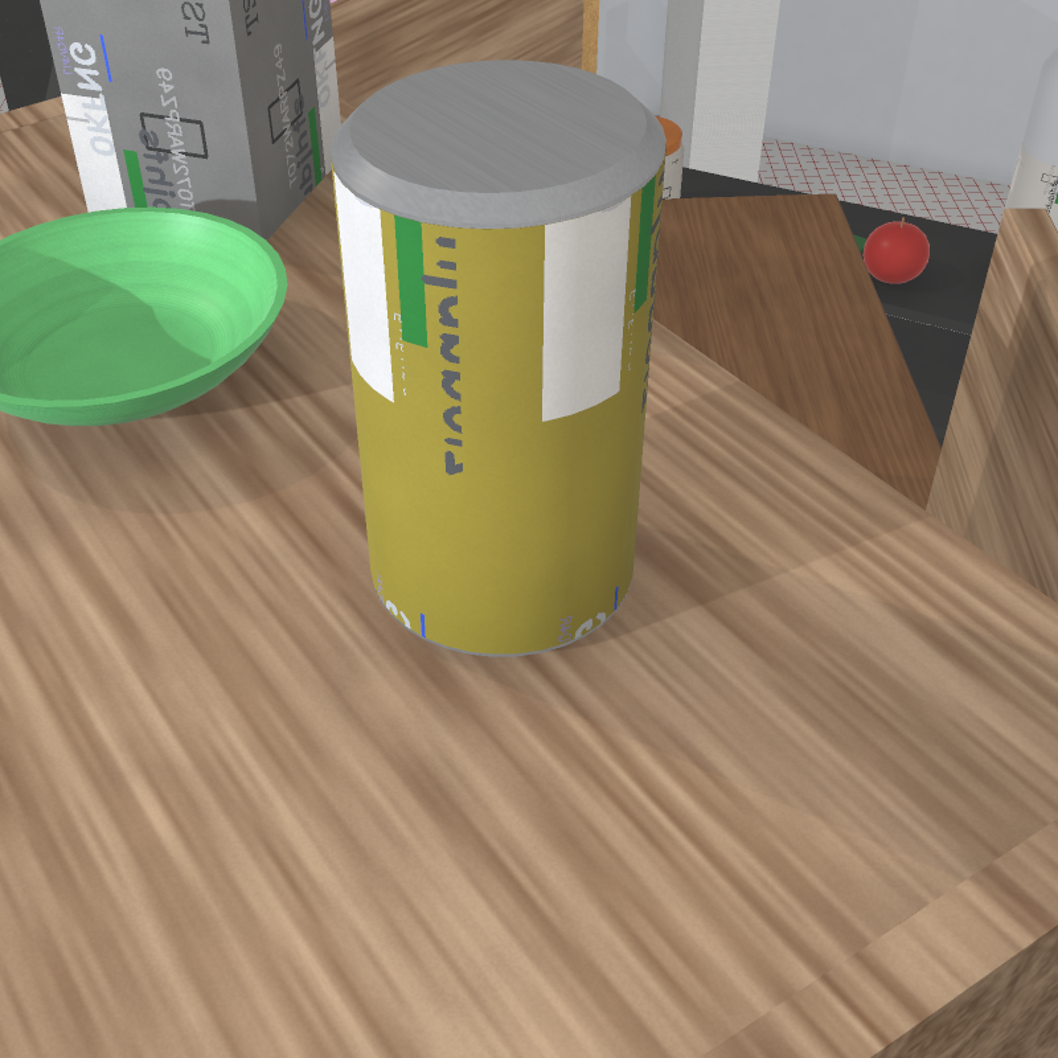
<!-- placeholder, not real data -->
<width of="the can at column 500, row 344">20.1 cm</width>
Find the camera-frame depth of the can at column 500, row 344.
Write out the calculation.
Real size ≈ 6.3 cm
Opposite edges: (349, 346), (648, 369)
Apparent size = √((648 − 349)² + (369 − 346)²) = 300 px
Focal length ≈ 1380 px
Depth = focal length × real size ÷ apparent size = 1380 × 6.3 ÷ 300 = 29.0 cm
